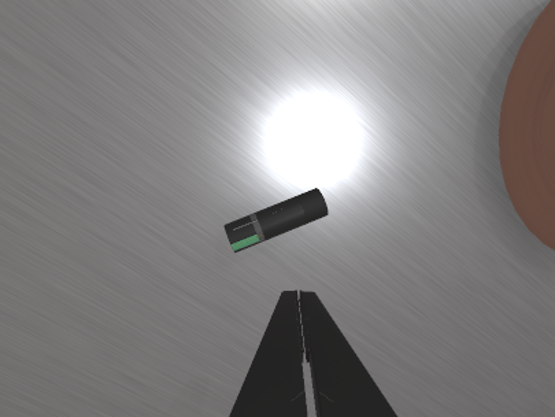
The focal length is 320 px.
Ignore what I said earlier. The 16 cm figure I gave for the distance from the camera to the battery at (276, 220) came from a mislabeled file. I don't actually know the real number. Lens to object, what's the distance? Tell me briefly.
Roughly 21.2 cm from the viewpoint.
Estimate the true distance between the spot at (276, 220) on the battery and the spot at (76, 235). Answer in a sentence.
They're about 13.5 cm apart.
